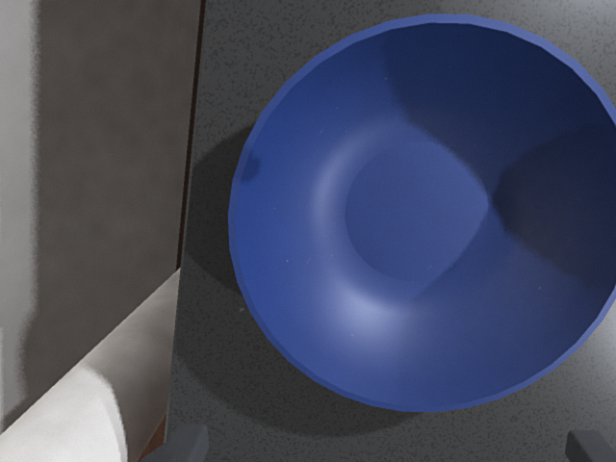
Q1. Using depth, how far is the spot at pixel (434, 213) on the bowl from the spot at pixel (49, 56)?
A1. 49.5 centimetres

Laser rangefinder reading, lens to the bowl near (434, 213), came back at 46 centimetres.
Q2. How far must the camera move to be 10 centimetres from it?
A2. 36 centimetres

